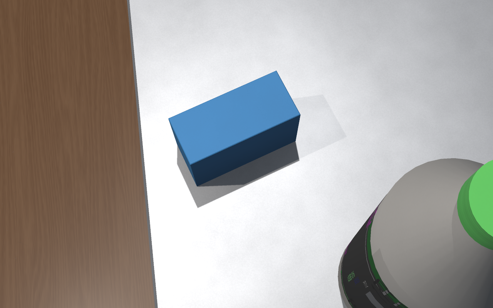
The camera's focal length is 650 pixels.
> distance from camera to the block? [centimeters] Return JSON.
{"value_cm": 38.1}
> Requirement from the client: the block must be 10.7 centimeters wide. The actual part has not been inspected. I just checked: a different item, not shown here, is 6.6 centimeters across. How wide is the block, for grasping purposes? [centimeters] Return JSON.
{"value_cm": 7.3}
